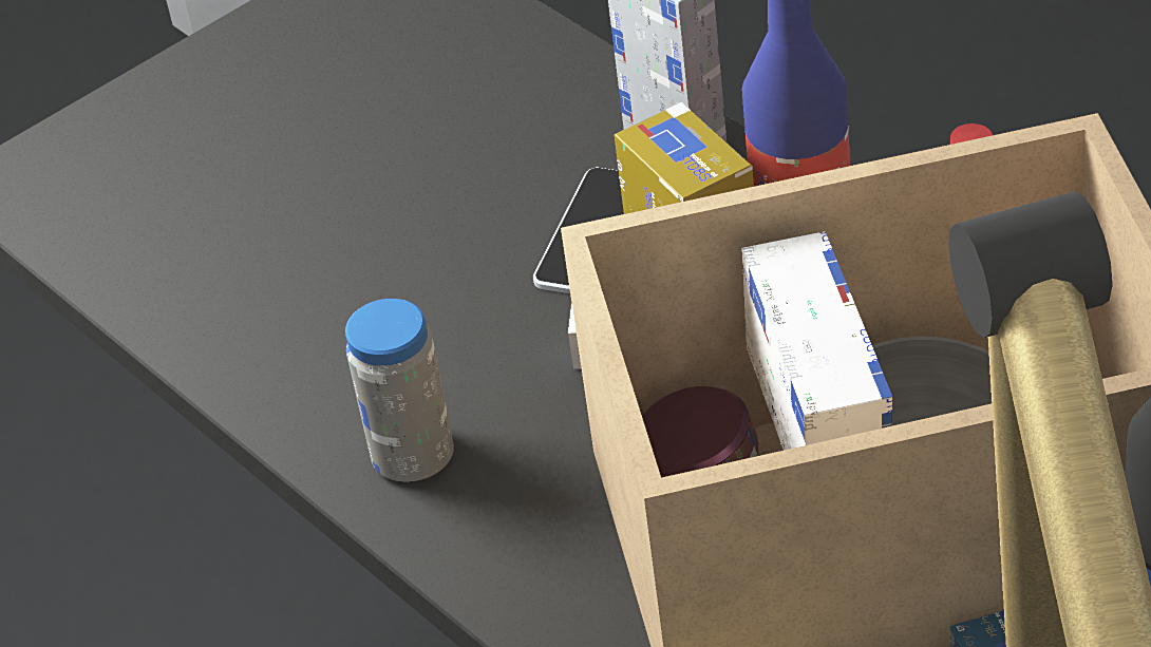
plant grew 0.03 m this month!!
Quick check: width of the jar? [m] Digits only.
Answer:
0.06
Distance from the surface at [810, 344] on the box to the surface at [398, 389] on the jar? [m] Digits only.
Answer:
0.31
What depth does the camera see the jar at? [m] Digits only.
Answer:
1.93
